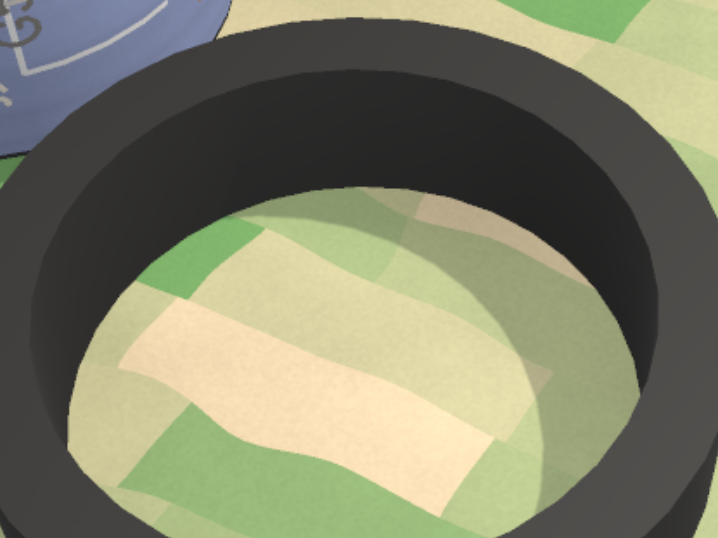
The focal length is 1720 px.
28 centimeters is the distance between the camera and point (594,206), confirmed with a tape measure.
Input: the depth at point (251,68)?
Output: approx. 28.9 centimeters
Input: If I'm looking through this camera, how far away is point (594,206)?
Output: 28 centimeters
